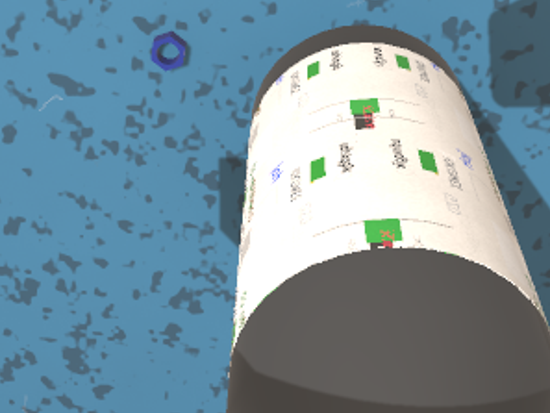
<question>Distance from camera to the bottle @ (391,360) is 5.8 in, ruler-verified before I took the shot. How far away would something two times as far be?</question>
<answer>11.6 in</answer>
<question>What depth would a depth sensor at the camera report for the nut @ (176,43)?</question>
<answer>10.2 in</answer>
